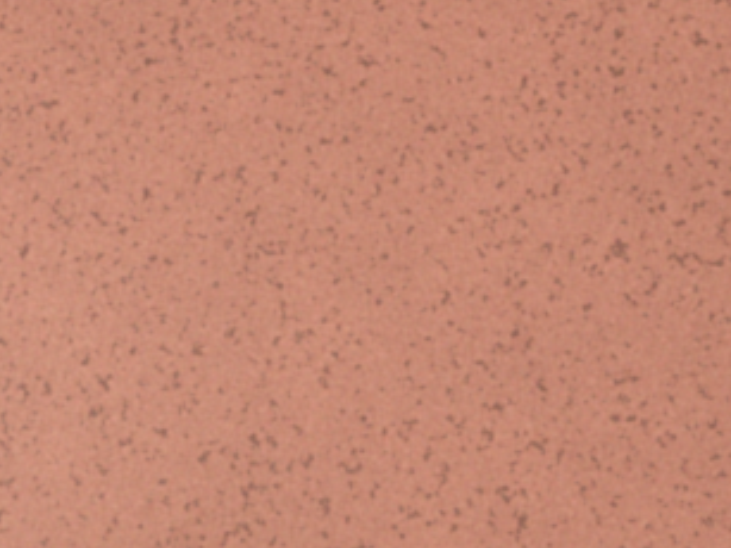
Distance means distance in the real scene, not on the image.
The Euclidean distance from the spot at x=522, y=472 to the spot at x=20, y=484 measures 5.5in.
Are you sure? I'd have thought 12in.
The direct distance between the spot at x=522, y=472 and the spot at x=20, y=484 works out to 5.5in.
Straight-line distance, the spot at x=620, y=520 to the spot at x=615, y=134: 4.3in.
